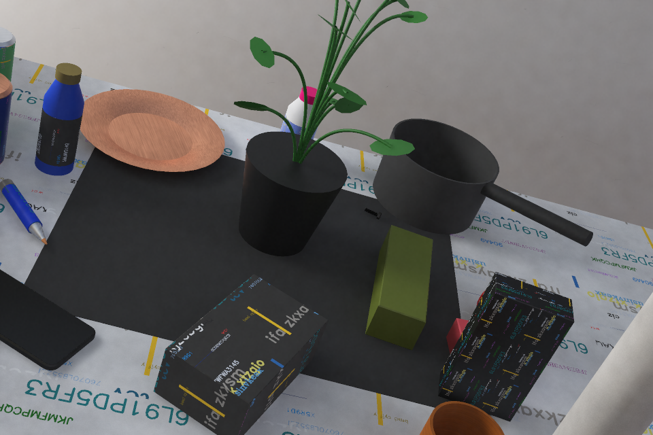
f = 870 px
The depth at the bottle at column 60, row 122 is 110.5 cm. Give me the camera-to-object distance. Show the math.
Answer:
Distance ≈ 110.5 cm (your figure)
So the depth is 110.5 cm.
